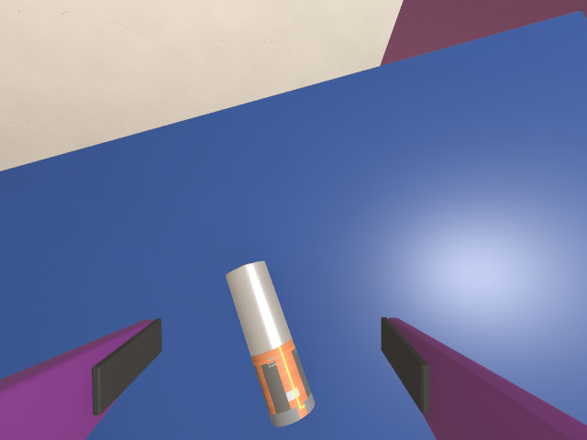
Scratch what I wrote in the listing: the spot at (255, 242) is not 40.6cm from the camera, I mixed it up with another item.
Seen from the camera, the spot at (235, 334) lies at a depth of 14.3cm.
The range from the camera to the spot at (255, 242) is 15.4cm.
